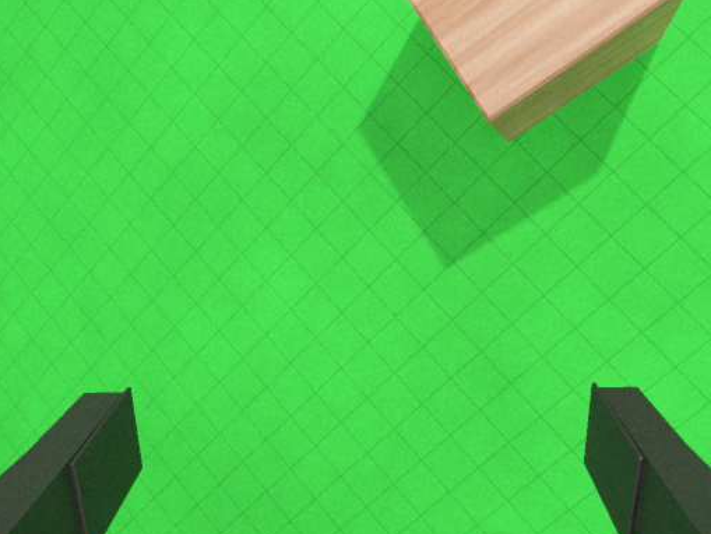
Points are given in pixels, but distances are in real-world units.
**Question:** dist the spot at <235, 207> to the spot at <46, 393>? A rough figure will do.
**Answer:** approximately 10 cm

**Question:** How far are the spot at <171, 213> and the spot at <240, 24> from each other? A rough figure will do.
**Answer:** approximately 6 cm

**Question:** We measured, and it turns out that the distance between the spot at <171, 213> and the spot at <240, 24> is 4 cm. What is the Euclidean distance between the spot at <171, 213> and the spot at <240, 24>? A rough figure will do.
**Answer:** 4 cm

